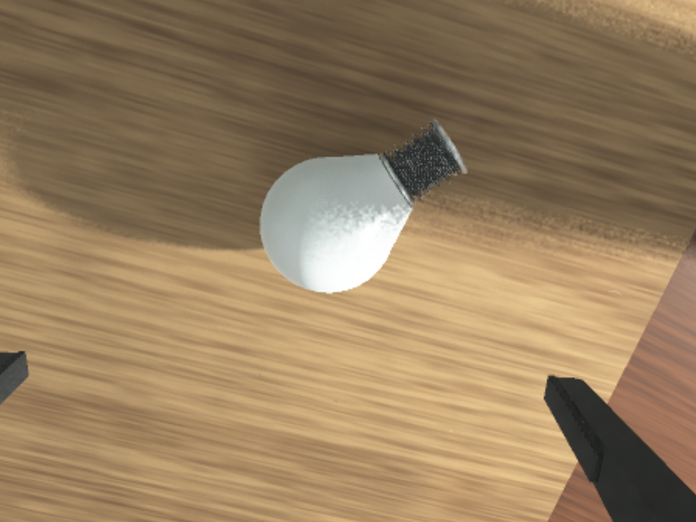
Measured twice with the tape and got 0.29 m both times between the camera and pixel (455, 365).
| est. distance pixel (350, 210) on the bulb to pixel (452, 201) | 0.07 m. |
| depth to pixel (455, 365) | 0.29 m. |
